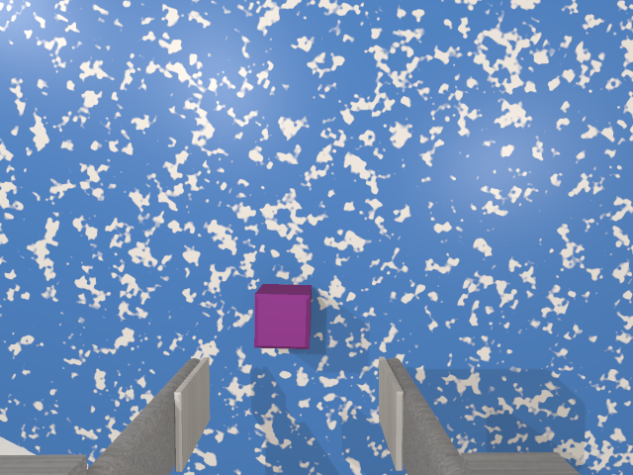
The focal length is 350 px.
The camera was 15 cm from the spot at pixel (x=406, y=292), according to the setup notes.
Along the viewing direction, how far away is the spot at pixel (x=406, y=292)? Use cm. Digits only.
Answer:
15
